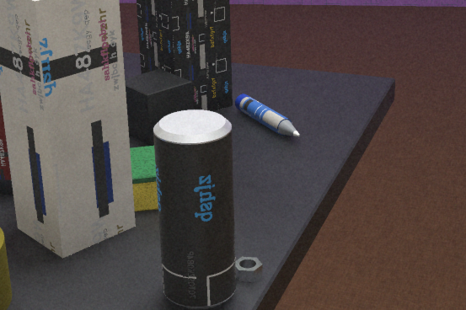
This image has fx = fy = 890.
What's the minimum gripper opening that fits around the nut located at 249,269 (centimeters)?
It measures about 2 cm.
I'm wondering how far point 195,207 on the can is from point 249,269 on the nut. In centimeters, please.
approx 8.9 cm
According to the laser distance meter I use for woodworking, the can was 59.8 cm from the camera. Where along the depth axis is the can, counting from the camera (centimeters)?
59.8 cm from the camera.
